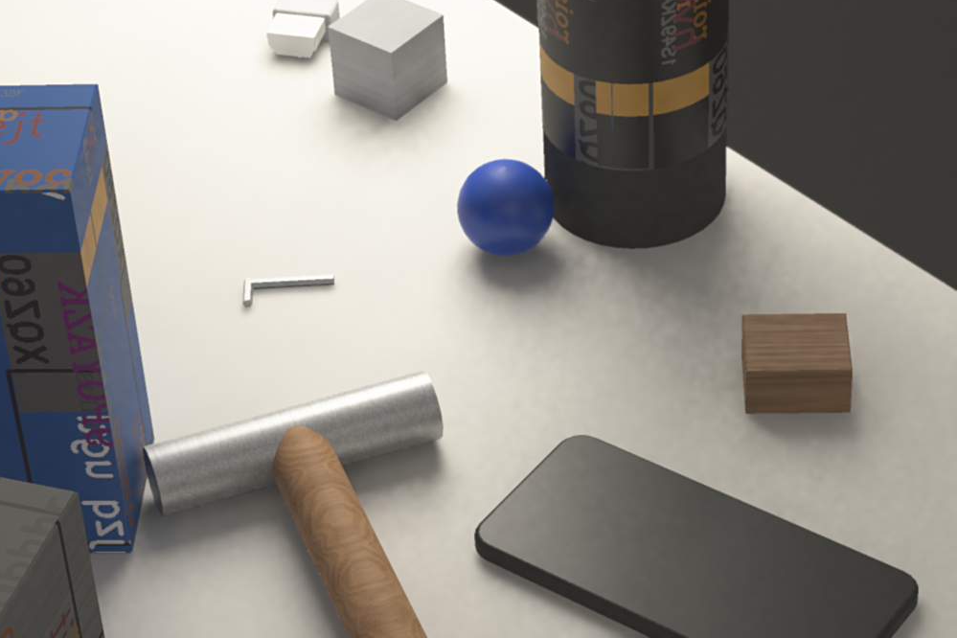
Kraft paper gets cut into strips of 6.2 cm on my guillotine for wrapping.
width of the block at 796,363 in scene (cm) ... 4
